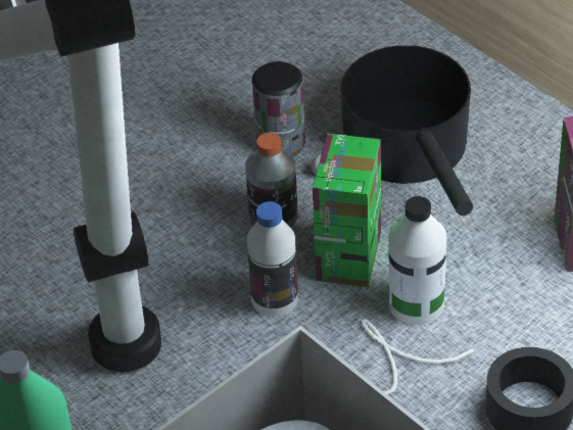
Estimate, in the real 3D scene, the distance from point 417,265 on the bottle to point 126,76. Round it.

~0.6 m

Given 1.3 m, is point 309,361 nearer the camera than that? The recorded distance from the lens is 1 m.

Yes

